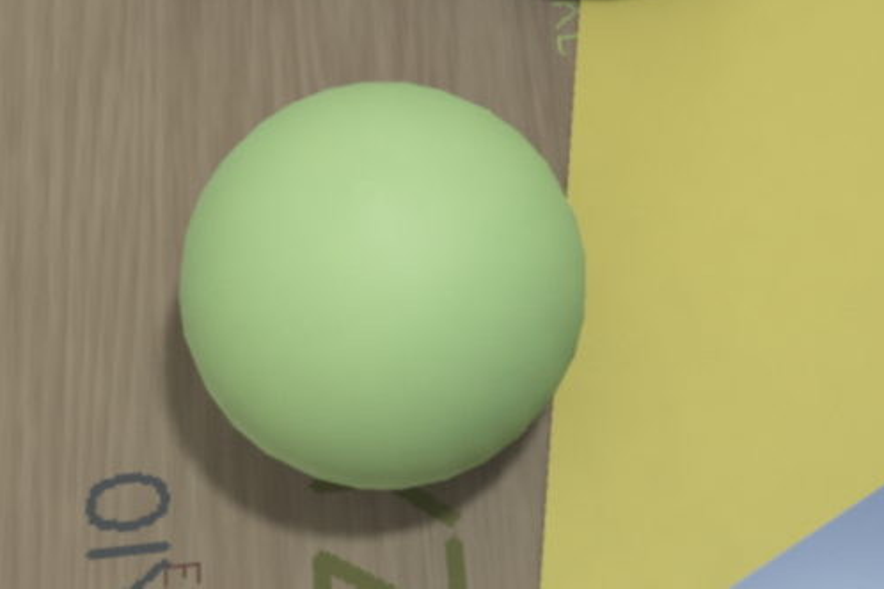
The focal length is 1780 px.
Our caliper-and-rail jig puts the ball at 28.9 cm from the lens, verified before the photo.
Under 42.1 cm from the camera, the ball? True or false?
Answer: True
